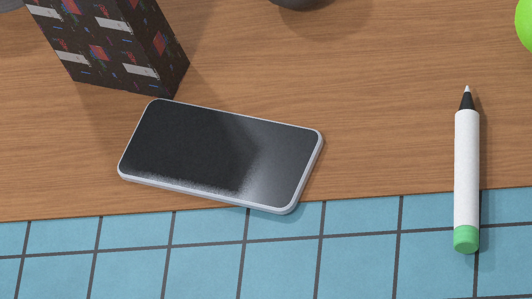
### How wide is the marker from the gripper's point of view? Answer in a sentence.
It measures about 0.02 meters.

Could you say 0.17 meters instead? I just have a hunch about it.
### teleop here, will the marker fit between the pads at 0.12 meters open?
Yes

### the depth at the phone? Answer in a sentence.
I'd estimate 1.72 meters.

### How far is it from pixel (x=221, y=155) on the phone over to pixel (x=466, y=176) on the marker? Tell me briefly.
0.2 meters

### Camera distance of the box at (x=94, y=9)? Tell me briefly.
About 1.69 meters from the camera.

